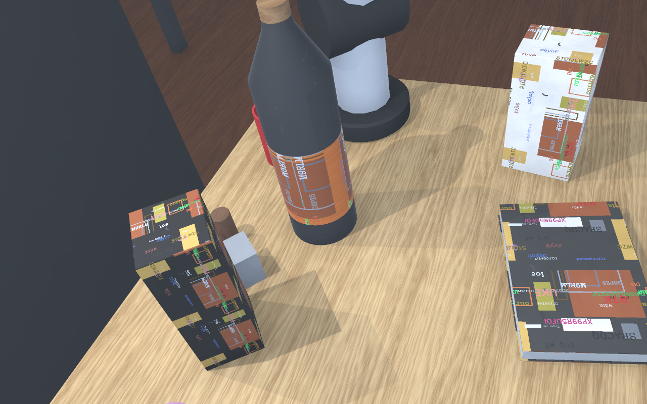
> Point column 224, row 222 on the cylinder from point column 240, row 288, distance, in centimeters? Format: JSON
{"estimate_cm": 12.4}
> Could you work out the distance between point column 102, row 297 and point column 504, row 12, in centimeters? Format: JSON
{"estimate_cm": 185.3}
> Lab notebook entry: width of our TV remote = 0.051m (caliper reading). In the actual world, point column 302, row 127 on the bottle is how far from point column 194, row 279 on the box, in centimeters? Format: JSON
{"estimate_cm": 18.6}
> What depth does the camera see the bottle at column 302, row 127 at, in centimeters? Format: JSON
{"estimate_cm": 53.9}
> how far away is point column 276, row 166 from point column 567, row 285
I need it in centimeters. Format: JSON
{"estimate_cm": 34.2}
